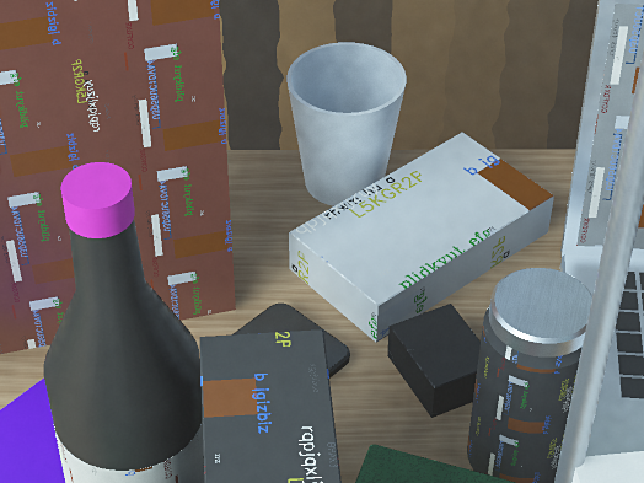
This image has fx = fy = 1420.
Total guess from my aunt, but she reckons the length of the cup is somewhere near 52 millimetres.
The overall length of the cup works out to 104 millimetres.
